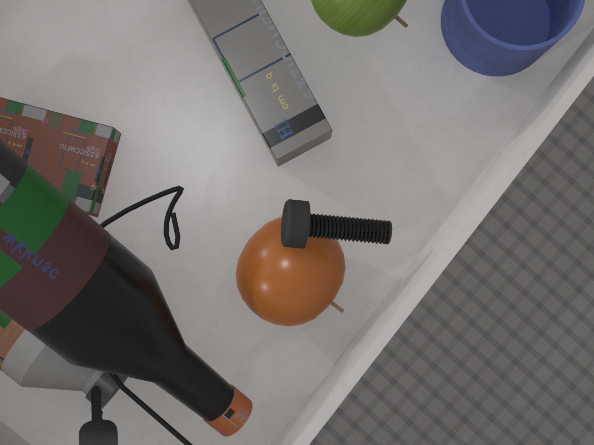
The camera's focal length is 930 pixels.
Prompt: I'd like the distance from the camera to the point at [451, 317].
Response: approximately 67.1 cm

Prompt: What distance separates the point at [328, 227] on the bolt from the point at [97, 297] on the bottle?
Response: approximately 14.9 cm

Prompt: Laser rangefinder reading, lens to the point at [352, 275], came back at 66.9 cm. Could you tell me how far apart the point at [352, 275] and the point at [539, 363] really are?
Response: approximately 14.8 cm

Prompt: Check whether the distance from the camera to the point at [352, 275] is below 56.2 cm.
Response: nope

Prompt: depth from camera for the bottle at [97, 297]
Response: approximately 53.9 cm

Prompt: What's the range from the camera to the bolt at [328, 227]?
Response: approximately 58.6 cm

